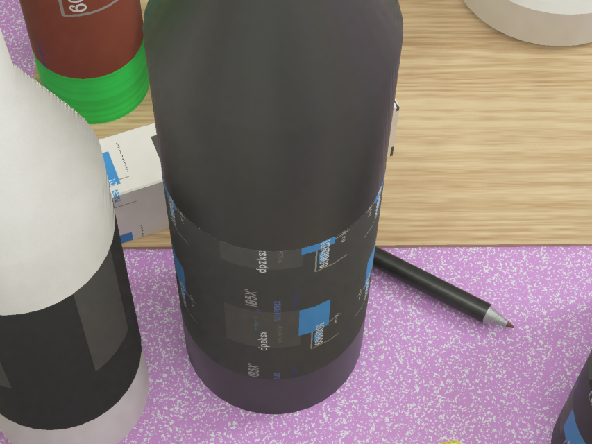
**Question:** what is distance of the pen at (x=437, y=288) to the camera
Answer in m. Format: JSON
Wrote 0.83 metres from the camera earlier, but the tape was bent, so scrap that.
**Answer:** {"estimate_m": 0.621}

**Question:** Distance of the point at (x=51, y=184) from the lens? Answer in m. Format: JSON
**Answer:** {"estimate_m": 0.42}

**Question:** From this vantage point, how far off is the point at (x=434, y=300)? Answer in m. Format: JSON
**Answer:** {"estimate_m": 0.631}

